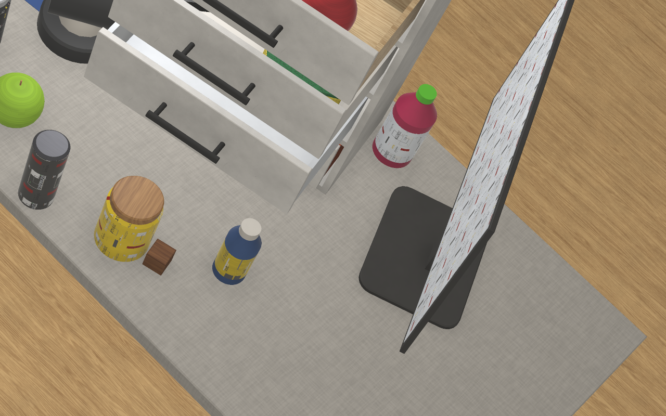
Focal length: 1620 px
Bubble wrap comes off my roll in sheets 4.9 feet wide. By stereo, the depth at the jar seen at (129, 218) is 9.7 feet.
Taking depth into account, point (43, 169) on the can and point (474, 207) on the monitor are 2.6 feet apart.
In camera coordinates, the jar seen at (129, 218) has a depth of 9.7 feet.
